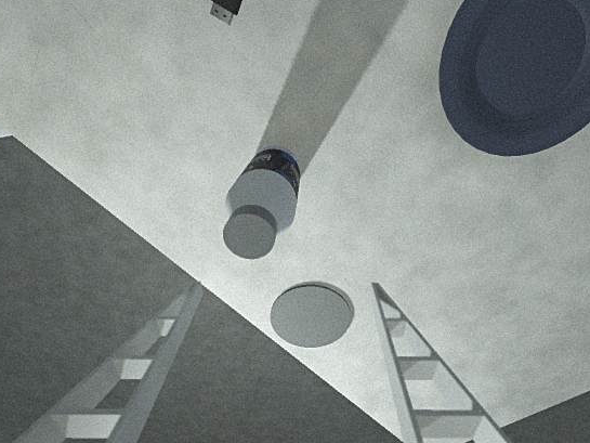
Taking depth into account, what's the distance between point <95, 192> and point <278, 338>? about 270 mm
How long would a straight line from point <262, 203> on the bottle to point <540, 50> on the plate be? about 261 mm
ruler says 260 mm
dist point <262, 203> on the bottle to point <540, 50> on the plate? 260 mm
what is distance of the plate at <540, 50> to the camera about 226 mm
